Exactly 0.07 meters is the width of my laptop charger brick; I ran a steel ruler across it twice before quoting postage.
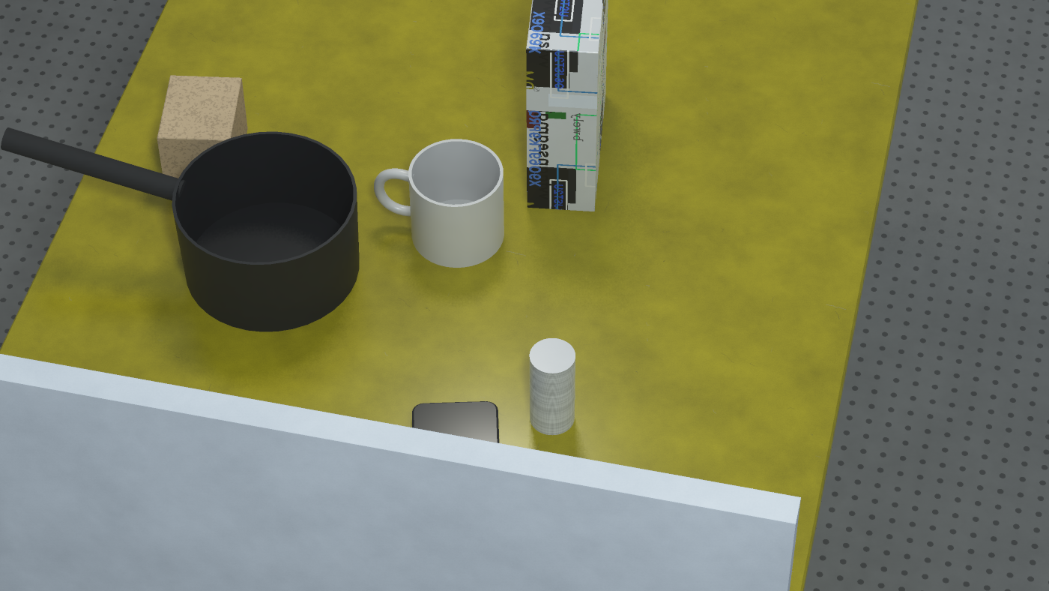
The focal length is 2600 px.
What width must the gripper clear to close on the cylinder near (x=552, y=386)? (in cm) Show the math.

Depth ≈ 228.2 cm
Edges: (530, 386), (575, 386)
Span in pixels = 575 − 530 = 45 px
True span = depth × span in pixels / focal length = 228.2 × 45 / 2600 = 3.9 cm
